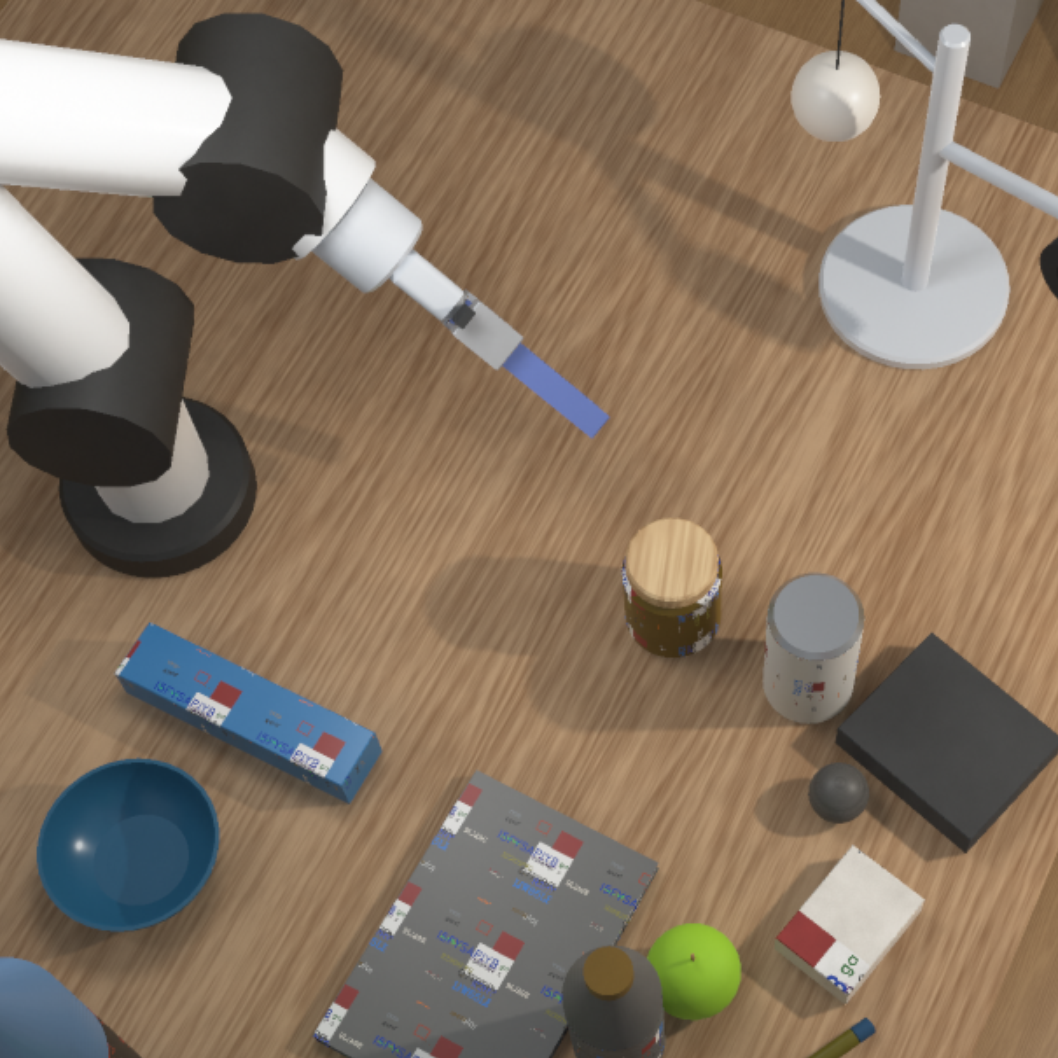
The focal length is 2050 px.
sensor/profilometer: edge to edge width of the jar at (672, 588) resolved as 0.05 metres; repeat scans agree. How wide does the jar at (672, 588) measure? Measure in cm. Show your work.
Real size = 5.0 cm, as given
There's nothing to calculate: the width is 5.0 cm.
